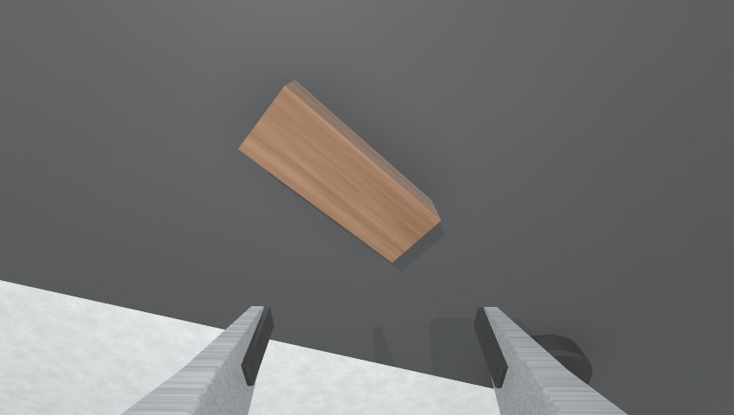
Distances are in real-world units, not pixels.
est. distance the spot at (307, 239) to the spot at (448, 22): 17 centimetres
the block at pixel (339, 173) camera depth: 18 centimetres
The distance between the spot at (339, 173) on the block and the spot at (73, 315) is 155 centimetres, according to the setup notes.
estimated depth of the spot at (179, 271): 25 centimetres
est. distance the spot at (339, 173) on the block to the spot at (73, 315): 155 centimetres
